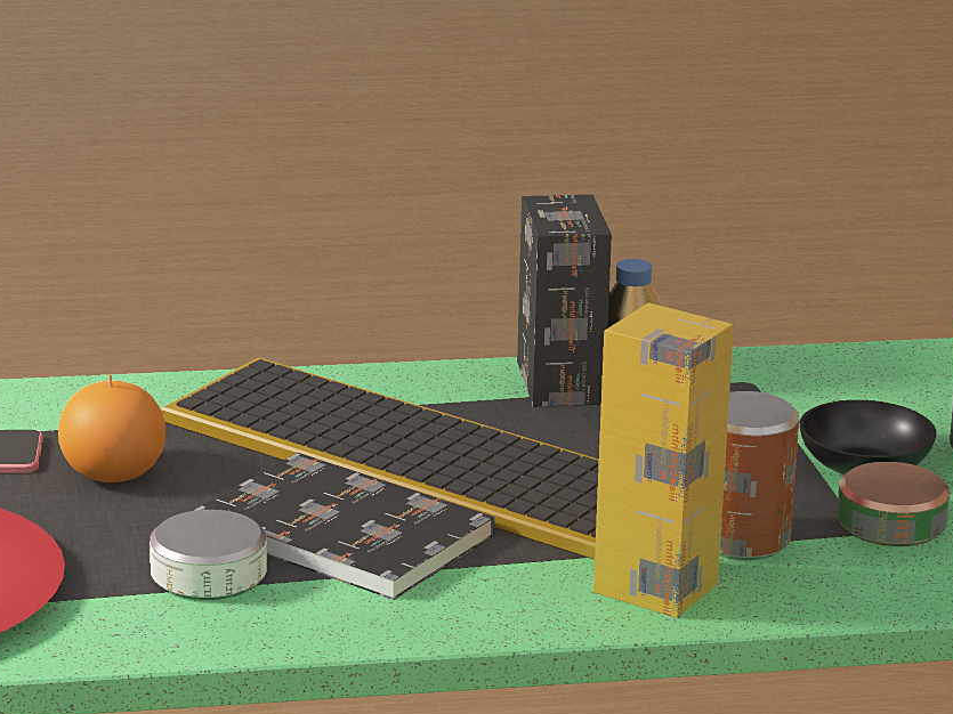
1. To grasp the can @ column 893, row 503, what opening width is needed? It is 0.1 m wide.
0.1 m
